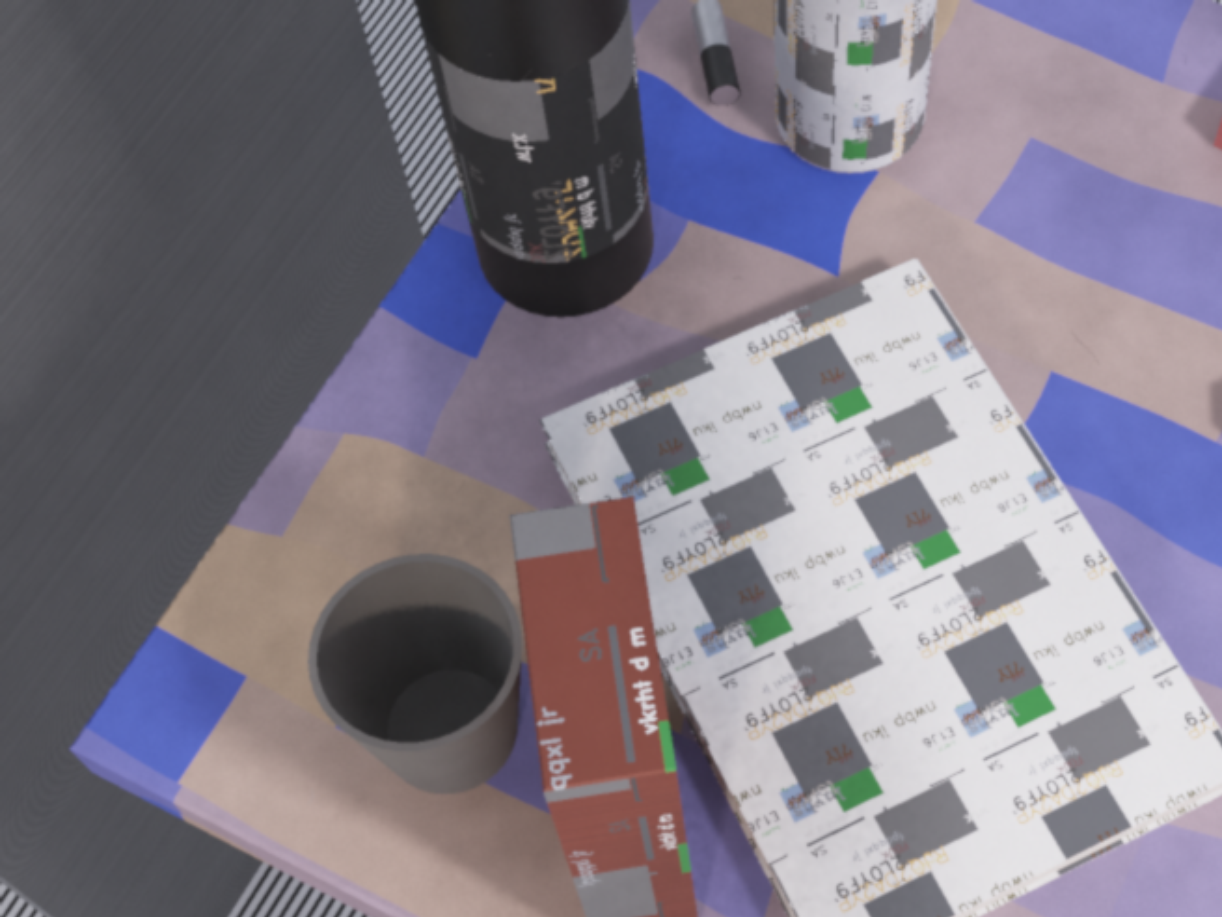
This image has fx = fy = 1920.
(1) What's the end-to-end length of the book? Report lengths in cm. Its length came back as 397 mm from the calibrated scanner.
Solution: 39.7 cm
